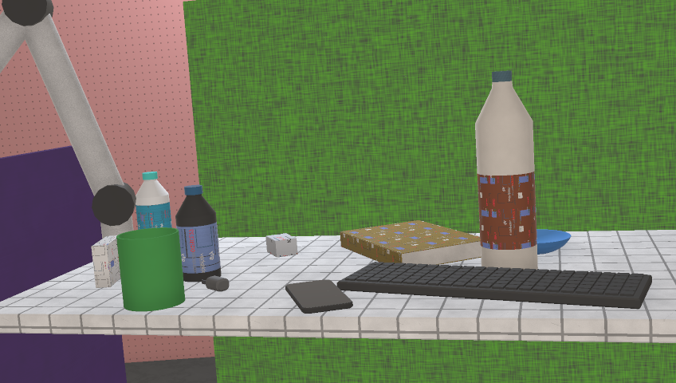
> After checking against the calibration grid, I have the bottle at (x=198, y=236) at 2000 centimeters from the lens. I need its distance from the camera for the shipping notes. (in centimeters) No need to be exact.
I think there's been a mix-up: it looks like 136 centimeters, not 2000 centimeters.
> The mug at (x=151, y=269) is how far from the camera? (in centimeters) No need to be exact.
120 centimeters
